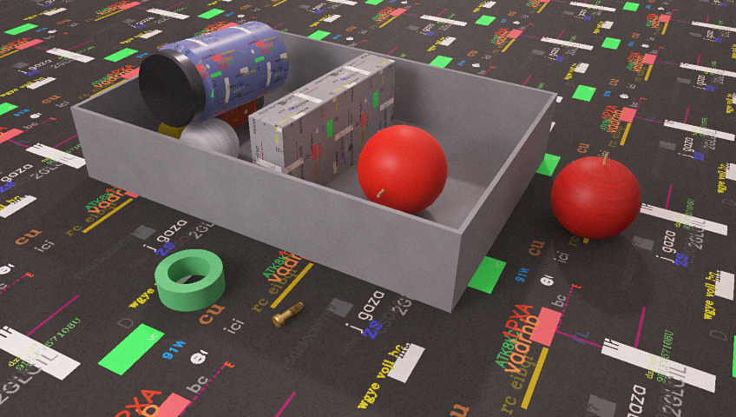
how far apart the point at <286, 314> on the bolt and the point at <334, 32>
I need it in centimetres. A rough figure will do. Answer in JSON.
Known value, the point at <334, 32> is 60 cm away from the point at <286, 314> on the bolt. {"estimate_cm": 60}
